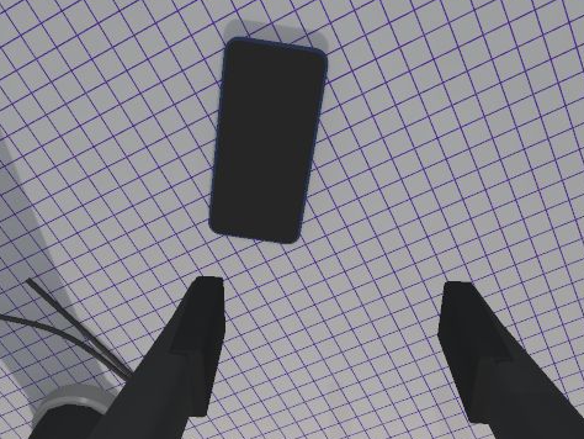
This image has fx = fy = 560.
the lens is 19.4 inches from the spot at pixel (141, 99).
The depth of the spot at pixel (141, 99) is 19.4 inches.
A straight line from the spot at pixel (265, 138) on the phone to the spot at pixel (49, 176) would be 8.2 inches long.
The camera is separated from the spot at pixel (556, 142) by 19.5 inches.
